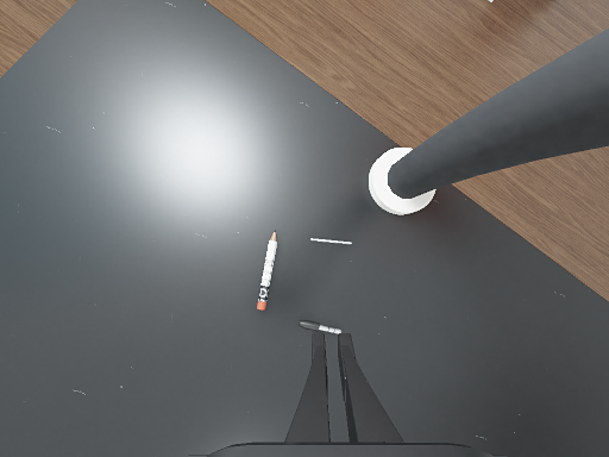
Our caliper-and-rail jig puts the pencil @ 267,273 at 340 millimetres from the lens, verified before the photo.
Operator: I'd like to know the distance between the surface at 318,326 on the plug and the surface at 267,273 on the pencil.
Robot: 86 millimetres
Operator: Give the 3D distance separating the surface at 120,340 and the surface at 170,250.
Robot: 111 millimetres
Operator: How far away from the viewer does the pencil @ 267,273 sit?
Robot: 340 millimetres
